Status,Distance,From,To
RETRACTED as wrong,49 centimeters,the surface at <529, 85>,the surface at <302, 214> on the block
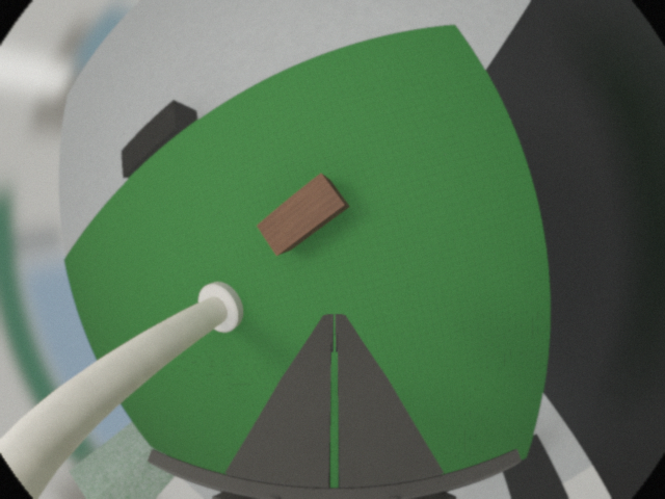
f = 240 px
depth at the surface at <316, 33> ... 112.5 centimeters
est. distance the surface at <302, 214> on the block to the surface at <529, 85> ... 54.3 centimeters
